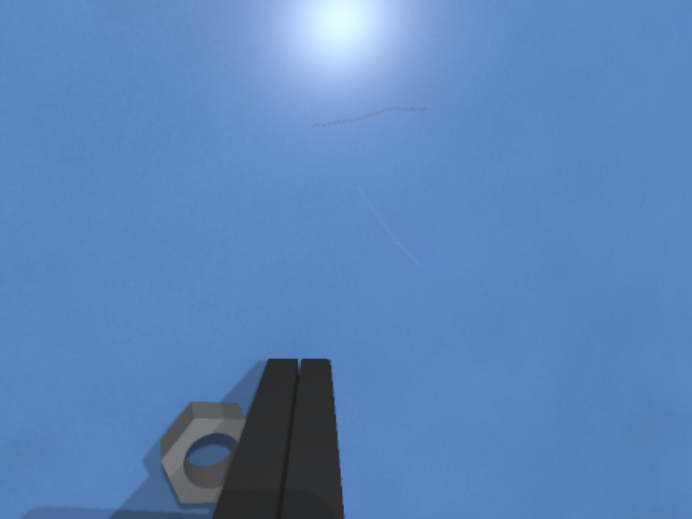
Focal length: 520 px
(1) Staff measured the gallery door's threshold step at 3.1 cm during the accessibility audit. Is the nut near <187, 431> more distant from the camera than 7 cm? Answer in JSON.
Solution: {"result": true}
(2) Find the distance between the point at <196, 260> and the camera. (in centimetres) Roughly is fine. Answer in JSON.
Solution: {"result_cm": 10}
